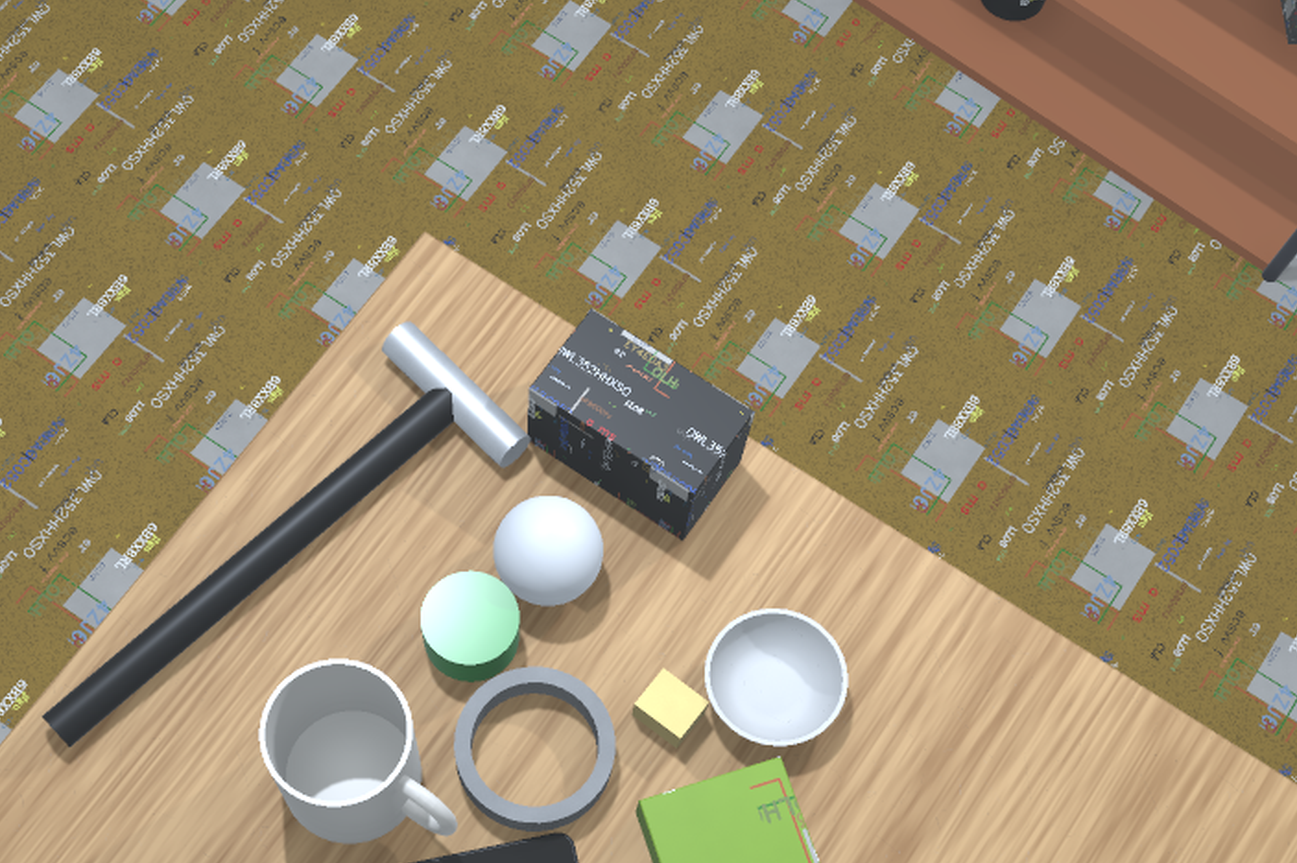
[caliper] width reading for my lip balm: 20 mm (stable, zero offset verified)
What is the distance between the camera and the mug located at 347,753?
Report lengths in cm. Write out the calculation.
Actual size: about 8.5 cm
Endpoints: (281, 791), (413, 735)
Apparent size = sqrt((413 - 281)^2 + (791 - 735)^2) = 143 px
Focal length: about 1790 px
Depth = focal length * actual size / apparent size = 1790 * 8.5 / 143 = 106.4 cm
